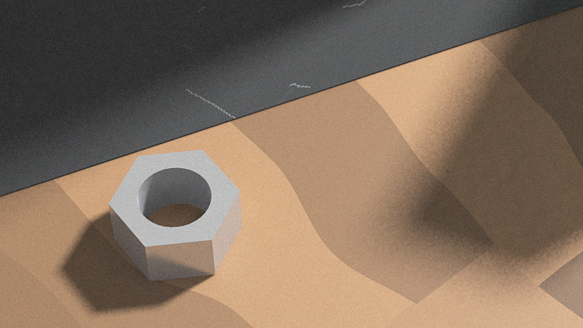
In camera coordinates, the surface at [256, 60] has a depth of 21.4 inches.
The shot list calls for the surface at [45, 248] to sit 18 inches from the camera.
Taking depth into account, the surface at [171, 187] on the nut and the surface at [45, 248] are 1.6 inches apart.
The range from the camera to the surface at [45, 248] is 19.7 inches.
